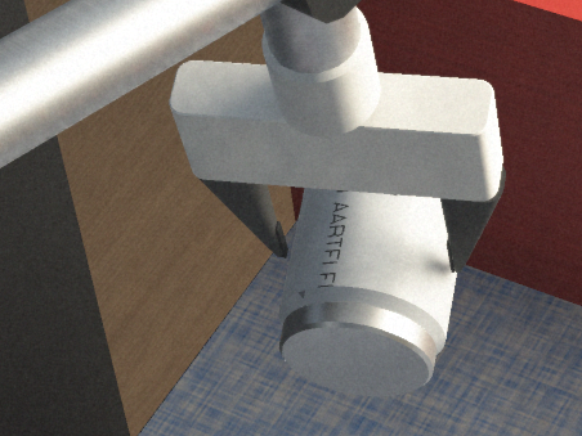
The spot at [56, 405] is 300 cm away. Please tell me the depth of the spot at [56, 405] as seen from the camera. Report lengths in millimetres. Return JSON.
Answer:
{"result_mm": 3000}
